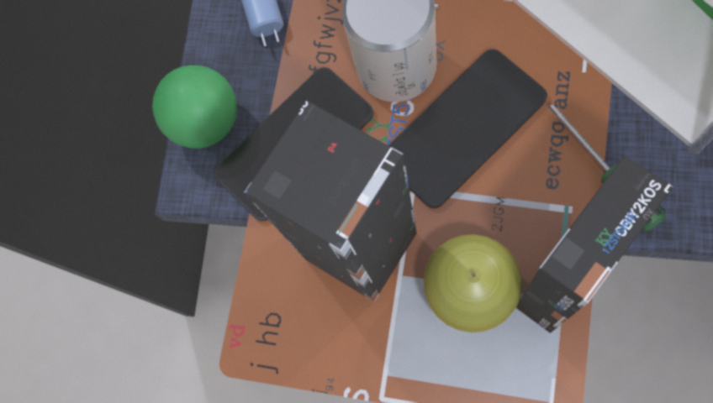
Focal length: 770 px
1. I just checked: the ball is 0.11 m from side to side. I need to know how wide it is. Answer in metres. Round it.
0.11 m wide.
